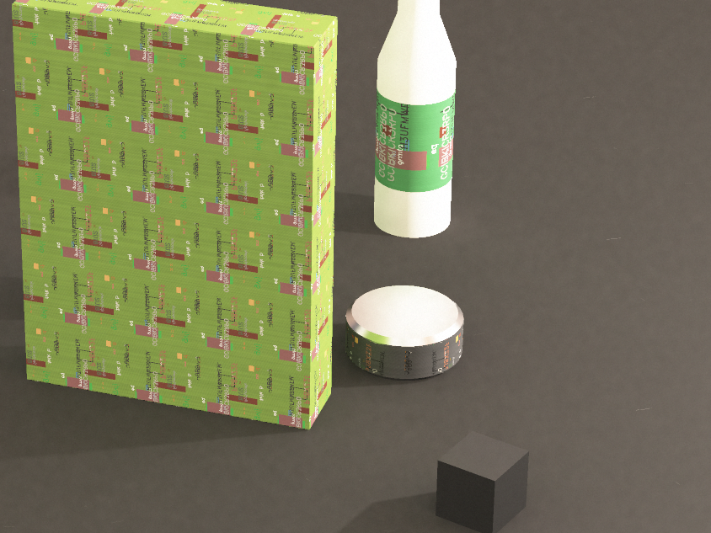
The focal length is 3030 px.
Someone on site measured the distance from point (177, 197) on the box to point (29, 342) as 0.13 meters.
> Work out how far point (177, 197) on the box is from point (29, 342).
0.13 meters
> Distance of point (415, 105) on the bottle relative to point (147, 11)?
0.26 meters
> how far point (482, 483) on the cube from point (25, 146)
0.29 meters
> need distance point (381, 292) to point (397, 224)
0.11 meters
